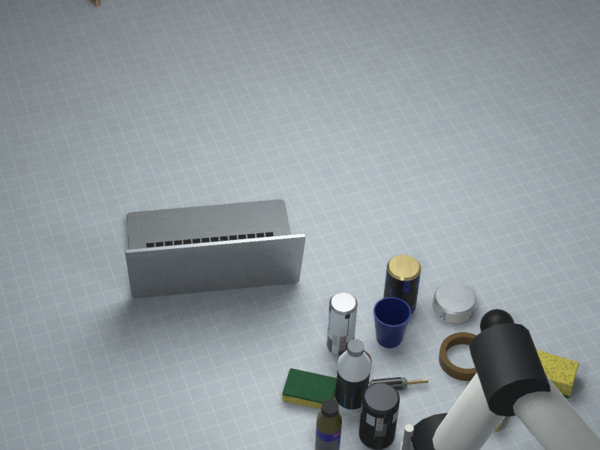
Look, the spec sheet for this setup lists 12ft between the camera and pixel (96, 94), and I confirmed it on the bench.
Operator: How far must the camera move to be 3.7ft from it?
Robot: 8.3ft
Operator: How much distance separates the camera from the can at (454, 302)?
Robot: Approx. 10.2ft
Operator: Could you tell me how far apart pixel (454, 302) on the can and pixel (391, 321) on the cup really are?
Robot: Approx. 0.5ft
